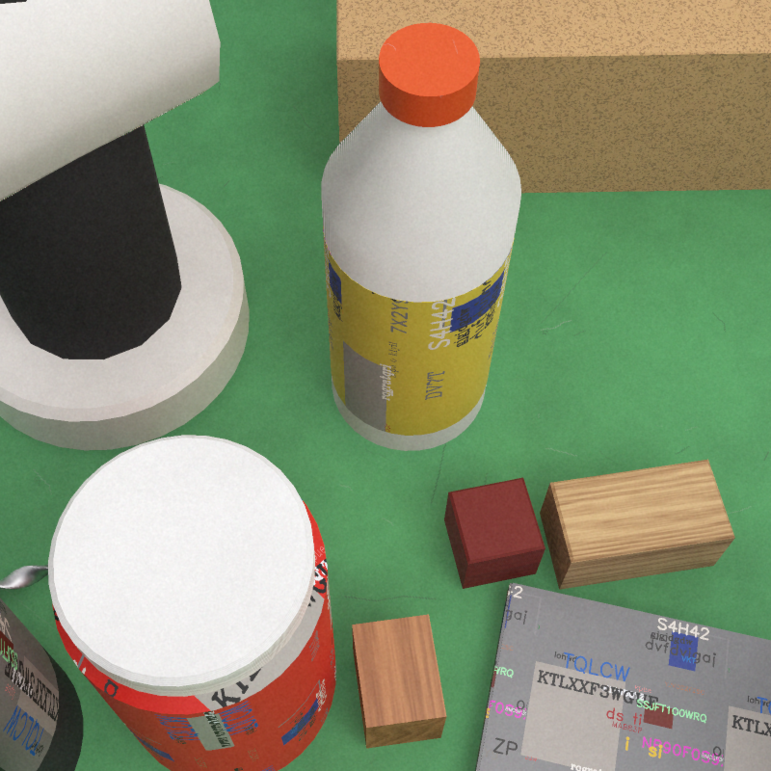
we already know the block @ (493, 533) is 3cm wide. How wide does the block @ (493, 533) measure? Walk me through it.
Real size = 3.0 cm (as stated)
So the width is 3.0 cm.
